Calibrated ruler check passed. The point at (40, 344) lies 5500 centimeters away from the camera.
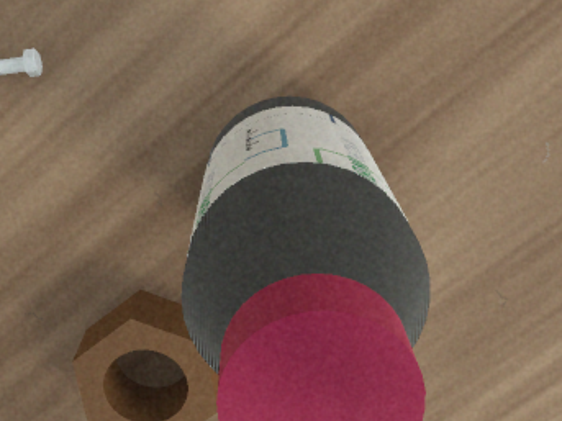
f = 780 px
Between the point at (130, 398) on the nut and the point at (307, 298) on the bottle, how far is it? around 14 centimeters
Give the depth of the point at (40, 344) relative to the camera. Roughly 23.8 centimeters. The 5500 centimeters figure must have the wrong number or unit.
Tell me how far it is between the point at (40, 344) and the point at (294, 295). around 15 centimeters
